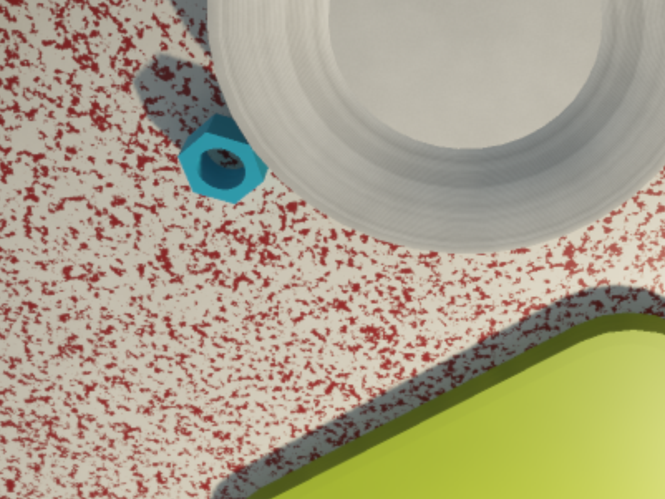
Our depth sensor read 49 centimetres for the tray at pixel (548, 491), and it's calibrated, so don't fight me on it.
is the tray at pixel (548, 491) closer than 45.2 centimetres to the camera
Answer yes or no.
no

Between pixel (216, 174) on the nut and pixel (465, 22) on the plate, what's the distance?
It comes to 12.4 centimetres.

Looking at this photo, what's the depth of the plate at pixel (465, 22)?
Depth: 33 centimetres.

